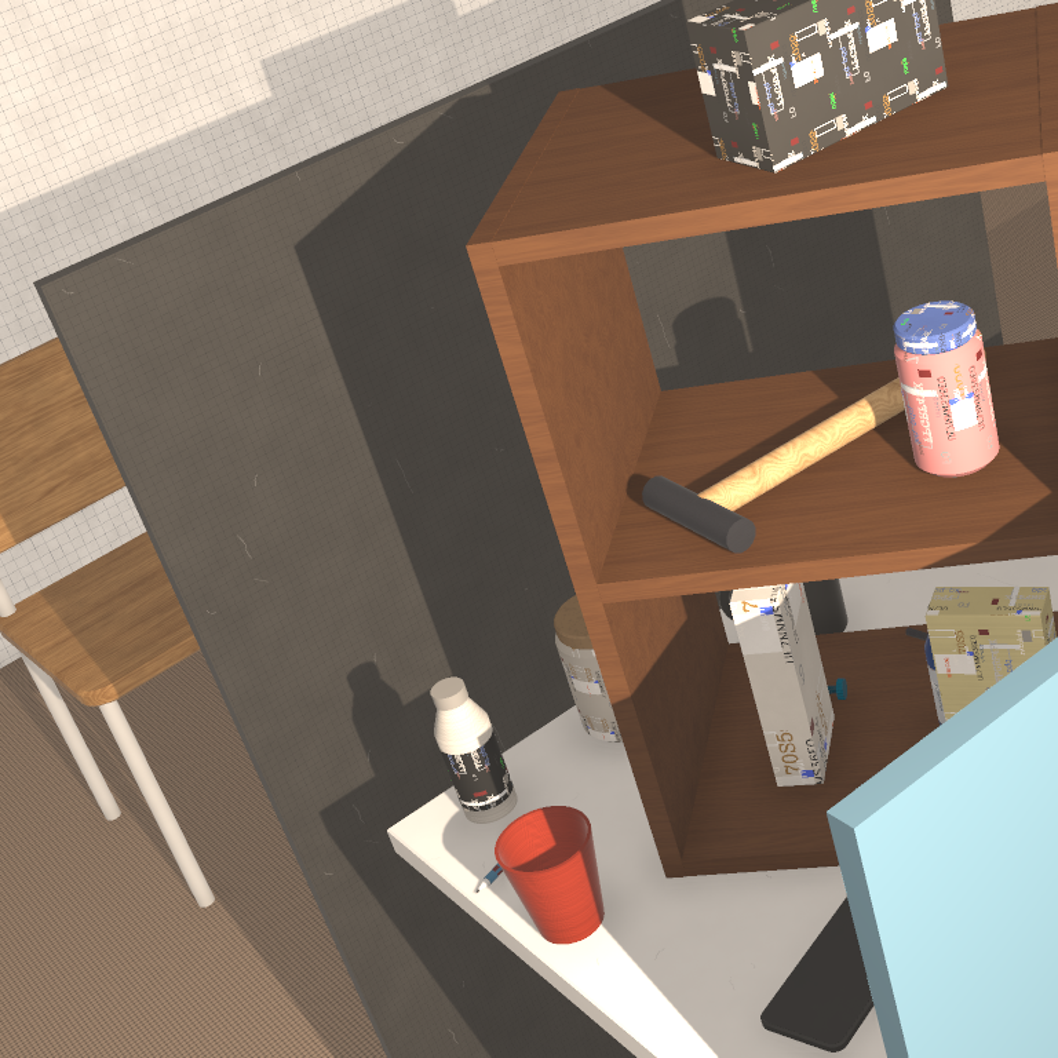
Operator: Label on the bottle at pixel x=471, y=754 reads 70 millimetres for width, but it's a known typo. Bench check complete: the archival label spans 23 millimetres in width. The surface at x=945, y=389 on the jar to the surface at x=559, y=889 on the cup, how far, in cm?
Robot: approx 48.9cm
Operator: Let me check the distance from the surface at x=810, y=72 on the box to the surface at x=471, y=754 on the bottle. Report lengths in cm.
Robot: It's about 68.2cm.
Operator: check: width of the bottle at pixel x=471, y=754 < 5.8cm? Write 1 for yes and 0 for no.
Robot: 1
